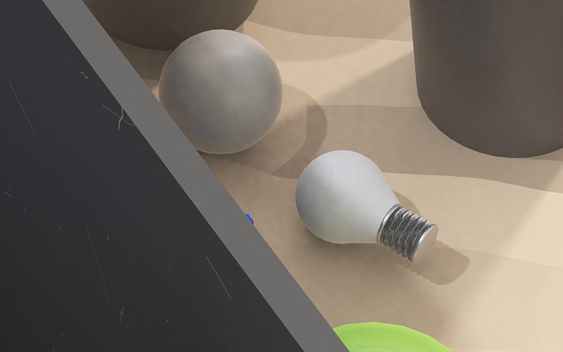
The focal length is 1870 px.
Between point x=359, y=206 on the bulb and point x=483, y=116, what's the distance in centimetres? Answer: 5.5
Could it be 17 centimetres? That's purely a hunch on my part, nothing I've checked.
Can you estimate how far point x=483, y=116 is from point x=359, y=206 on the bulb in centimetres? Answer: 5.5
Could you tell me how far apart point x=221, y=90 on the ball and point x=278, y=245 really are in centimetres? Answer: 5.2
